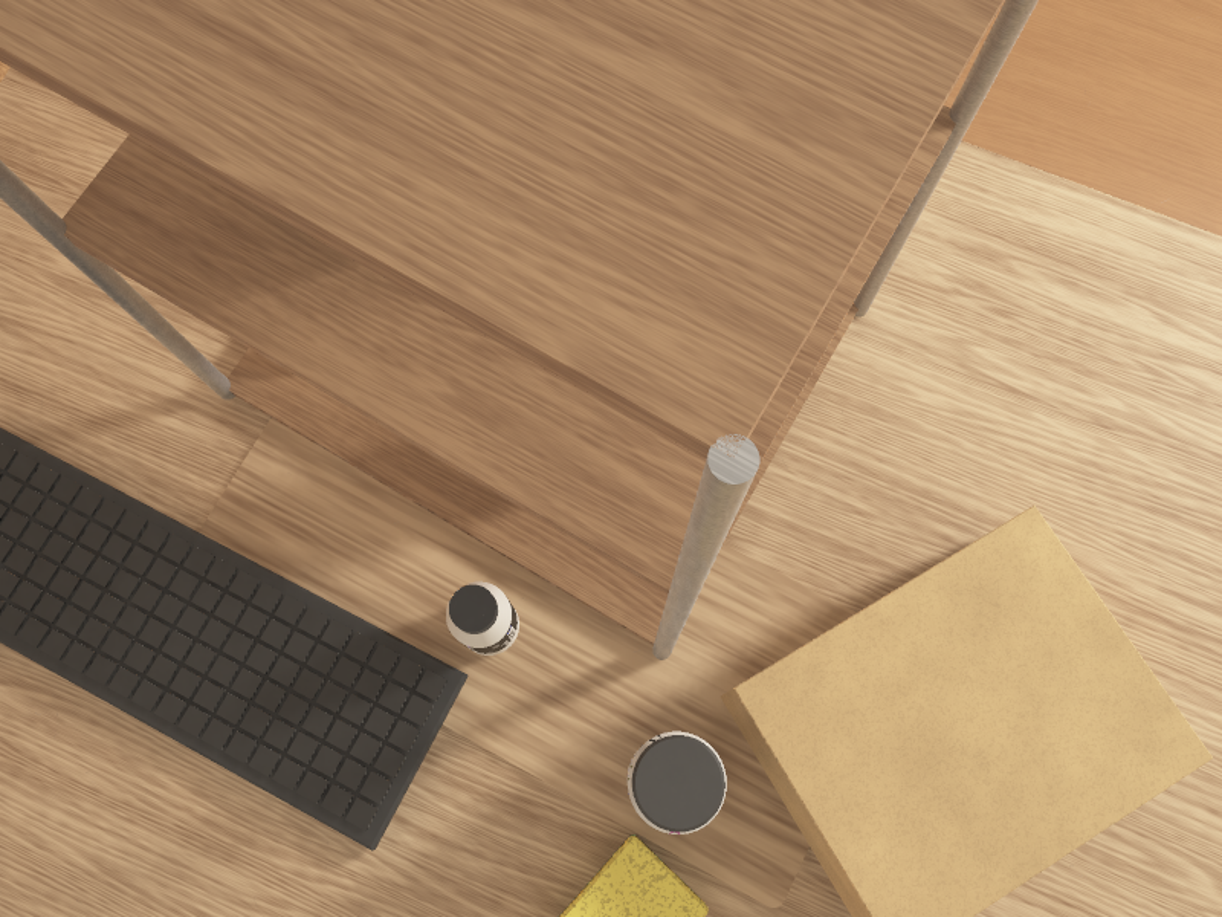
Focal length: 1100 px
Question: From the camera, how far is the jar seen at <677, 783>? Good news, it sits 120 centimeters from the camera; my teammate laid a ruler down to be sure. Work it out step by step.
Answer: Depth ≈ 120.0 cm, as given
No estimate is needed, so the answer is 120.0 cm.
